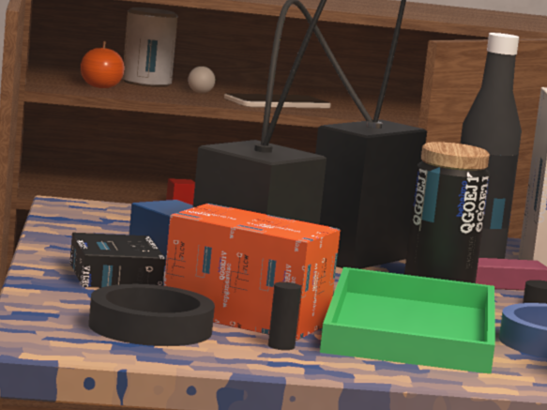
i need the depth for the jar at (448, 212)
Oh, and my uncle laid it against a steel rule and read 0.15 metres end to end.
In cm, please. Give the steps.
Actual size = 15.0 cm (your figure)
Opposite edges: (439, 279), (456, 144)
Size in the image = sqrt((456 - 439)^2 + (279 - 144)^2) = 136 px
Focal length: about 1820 px
Depth = focal length * actual size / size in the image = 1820 * 15.0 / 136 = 200.7 cm
